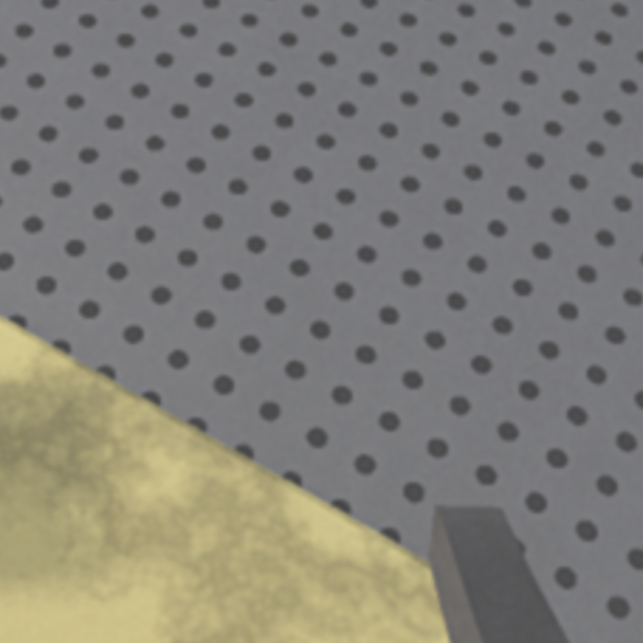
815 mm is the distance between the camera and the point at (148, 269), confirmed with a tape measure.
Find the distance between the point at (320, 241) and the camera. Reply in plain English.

The depth is 846 mm.

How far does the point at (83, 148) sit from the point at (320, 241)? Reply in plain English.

It comes to 192 mm.

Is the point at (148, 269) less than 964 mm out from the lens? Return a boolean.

True

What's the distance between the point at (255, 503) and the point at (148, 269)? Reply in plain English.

Straight line: 635 mm.

